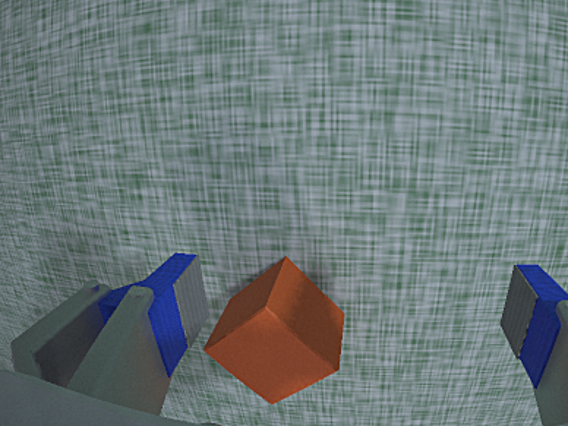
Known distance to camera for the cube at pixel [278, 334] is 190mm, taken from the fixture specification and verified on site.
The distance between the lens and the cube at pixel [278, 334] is 190mm.
